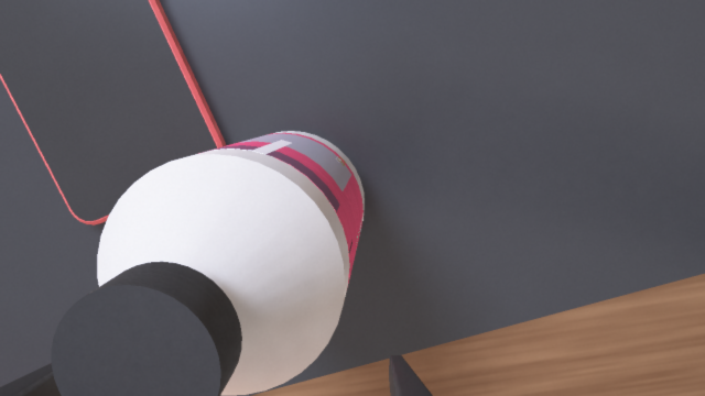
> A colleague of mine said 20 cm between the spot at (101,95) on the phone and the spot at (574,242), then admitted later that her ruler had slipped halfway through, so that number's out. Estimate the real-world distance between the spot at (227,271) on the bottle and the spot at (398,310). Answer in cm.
The vector from the spot at (227,271) on the bottle to the spot at (398,310) has a length of 15 cm.
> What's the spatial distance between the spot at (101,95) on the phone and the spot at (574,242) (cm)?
A straight line from the spot at (101,95) on the phone to the spot at (574,242) would be 21 cm long.
